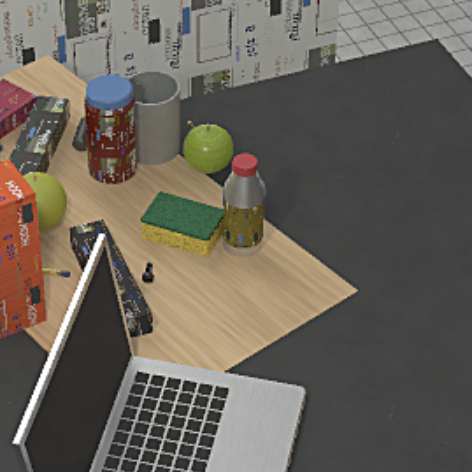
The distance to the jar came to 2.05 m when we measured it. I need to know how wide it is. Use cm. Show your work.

Distance from the camera ≈ 205.0 cm (given)
Edge pixels: (87, 130), (134, 128)
Apparent size = √((134 − 87)² + (130 − 128)²) = 47 px
Focal length ≈ 1540 px
Real size = distance from the camera × apparent size ÷ focal length = 205.0 × 47 ÷ 1540 = 6.3 cm
